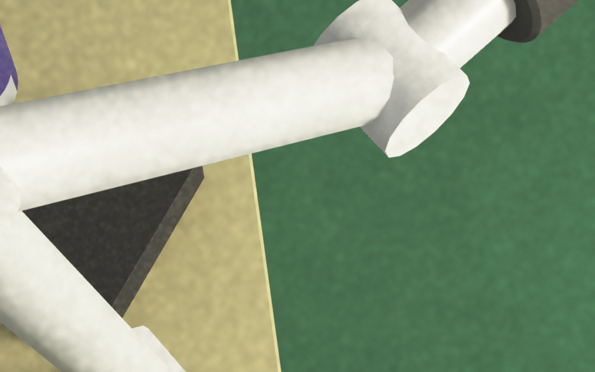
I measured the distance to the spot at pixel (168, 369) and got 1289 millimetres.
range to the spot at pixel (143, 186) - 1449 millimetres
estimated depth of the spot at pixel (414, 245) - 2265 millimetres
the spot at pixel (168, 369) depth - 1289 millimetres
